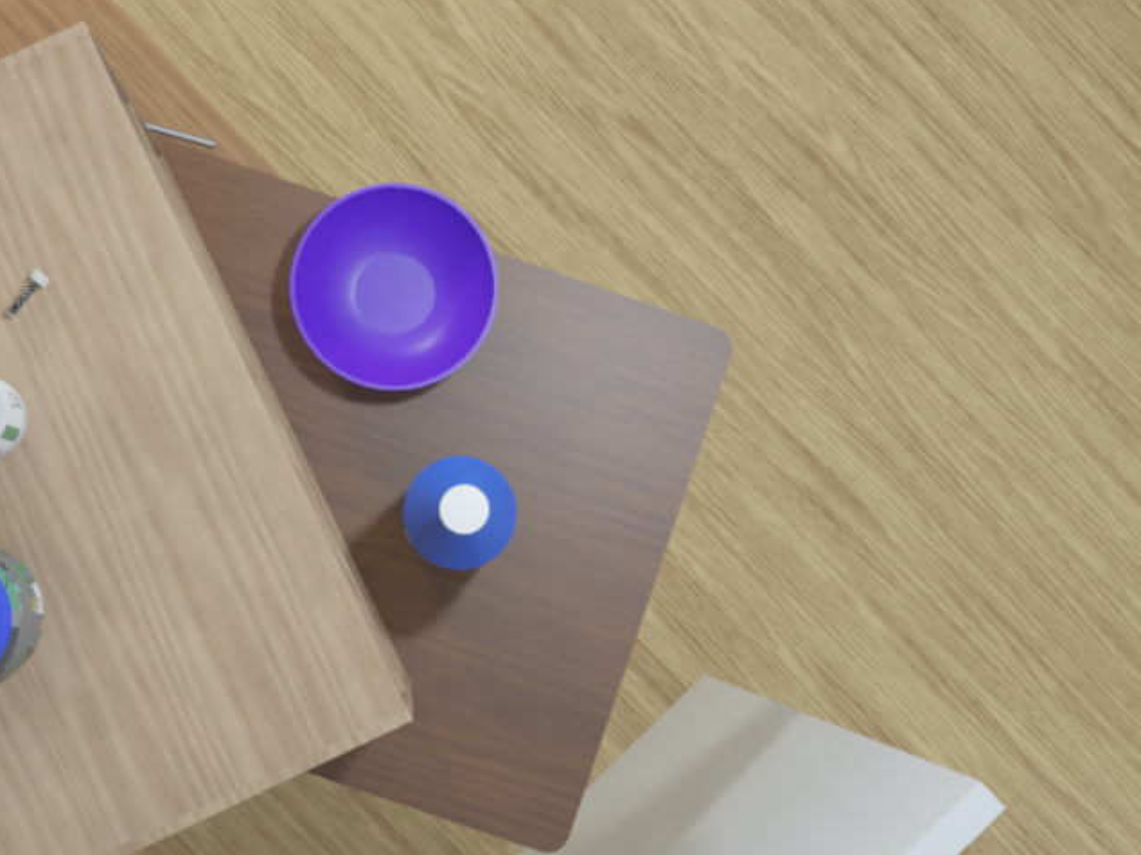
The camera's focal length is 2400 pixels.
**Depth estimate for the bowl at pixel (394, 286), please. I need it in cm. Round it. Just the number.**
179

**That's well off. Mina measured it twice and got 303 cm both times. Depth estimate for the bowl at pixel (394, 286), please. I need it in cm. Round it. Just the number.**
303

